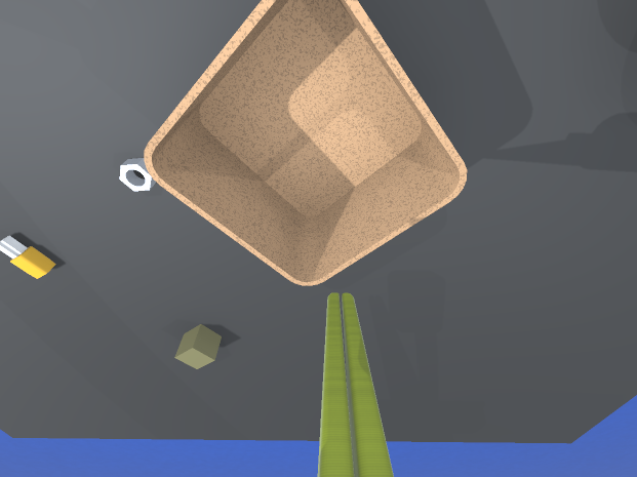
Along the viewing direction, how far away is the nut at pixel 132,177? 8.7 inches
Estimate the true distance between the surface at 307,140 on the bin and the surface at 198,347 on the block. 9 inches
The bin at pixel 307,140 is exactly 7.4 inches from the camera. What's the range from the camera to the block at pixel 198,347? 11.2 inches
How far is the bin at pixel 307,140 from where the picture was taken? 7.4 inches
